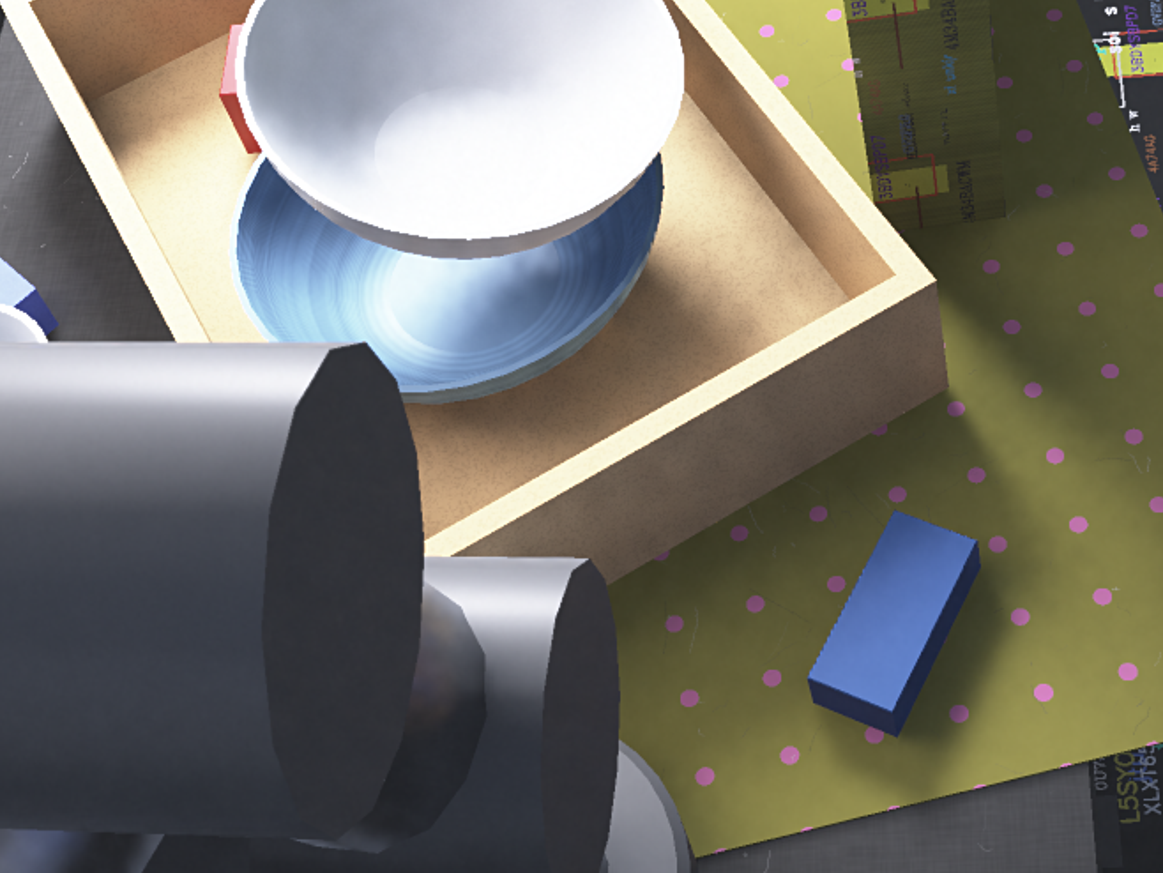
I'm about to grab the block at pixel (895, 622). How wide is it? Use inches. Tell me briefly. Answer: Measured across, the block at pixel (895, 622) comes to 1.5 in.
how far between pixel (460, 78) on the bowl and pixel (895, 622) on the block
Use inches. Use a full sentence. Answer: The vector from pixel (460, 78) on the bowl to pixel (895, 622) on the block has a length of 12.2 in.
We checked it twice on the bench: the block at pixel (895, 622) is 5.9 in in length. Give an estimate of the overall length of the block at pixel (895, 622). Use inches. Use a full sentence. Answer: The overall length of the block at pixel (895, 622) works out to 5.9 in.
